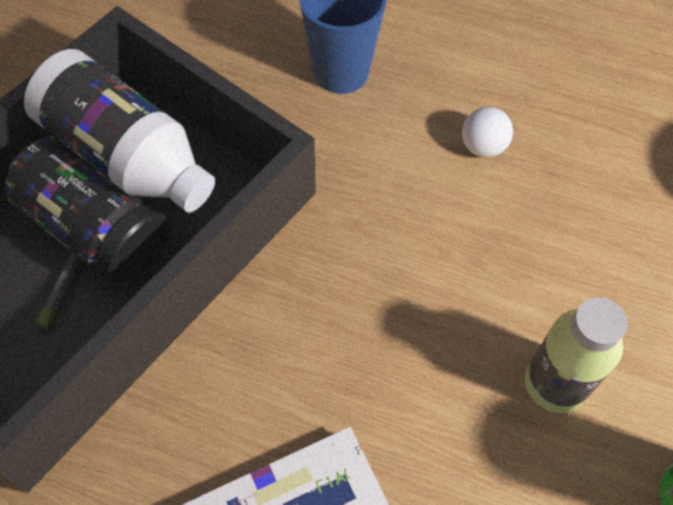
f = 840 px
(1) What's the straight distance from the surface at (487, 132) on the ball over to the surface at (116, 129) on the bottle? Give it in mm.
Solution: about 280 mm
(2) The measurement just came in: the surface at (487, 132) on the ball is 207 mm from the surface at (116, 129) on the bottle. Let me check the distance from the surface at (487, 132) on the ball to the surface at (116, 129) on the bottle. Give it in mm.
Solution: 207 mm
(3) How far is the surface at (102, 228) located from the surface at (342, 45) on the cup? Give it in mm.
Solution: about 170 mm
